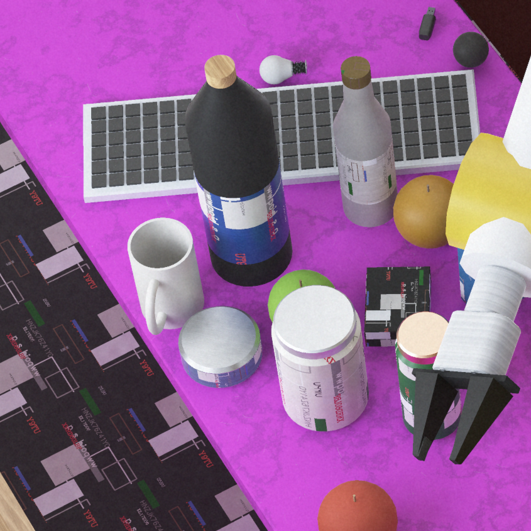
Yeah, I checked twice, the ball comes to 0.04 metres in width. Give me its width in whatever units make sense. 0.04 metres
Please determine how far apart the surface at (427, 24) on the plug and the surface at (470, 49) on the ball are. Approx. 0.08 metres
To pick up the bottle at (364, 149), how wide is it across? Approx. 0.06 metres
